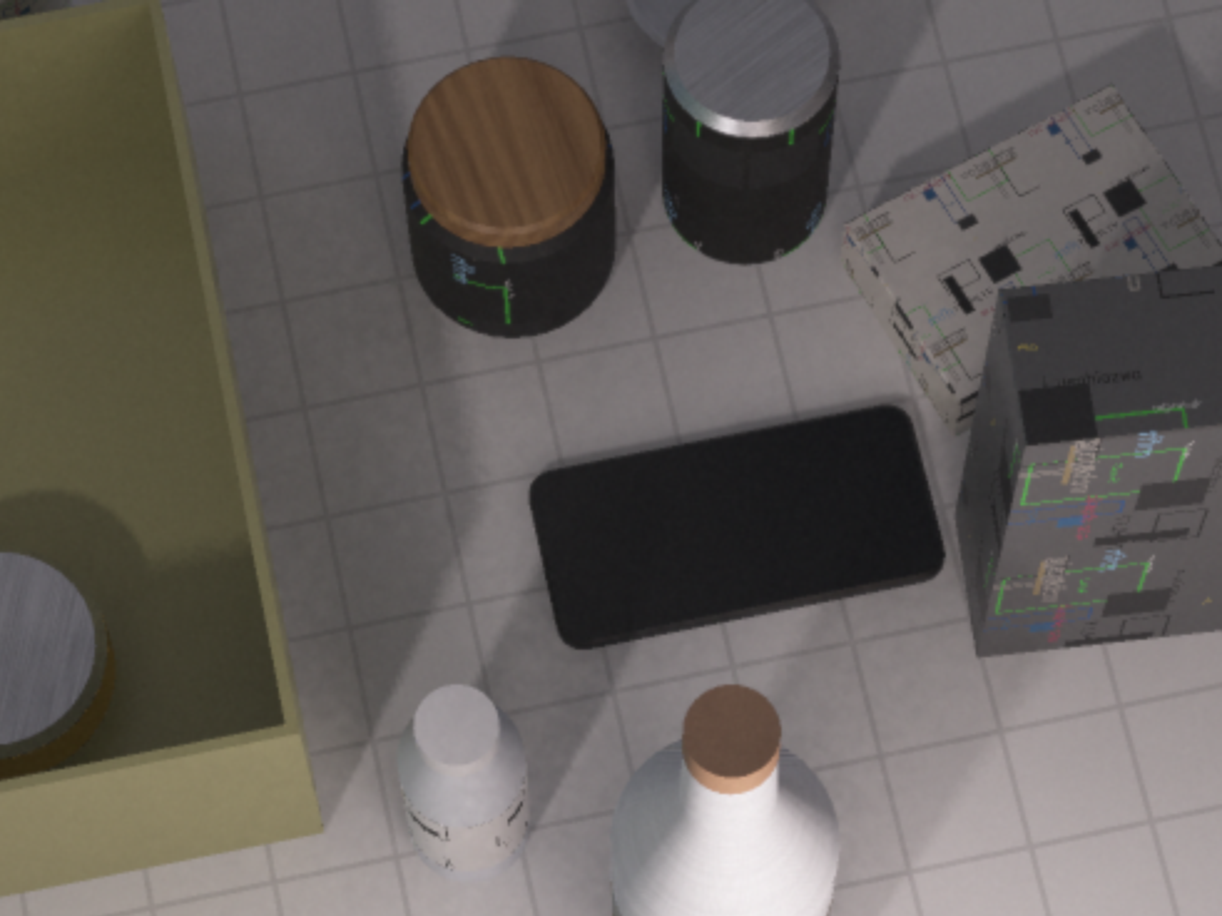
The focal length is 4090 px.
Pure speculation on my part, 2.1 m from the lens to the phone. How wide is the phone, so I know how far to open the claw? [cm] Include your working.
Distance from the camera ~ 158.1 cm
Endpoints: (719, 439), (755, 617)
Size in the image = sqrt((755 - 719)**2 + (617 - 439)**2) = 182 px
Actual size = distance from the camera * size in the image / focal length = 158.1 * 182 / 4090 = 7.0 cm
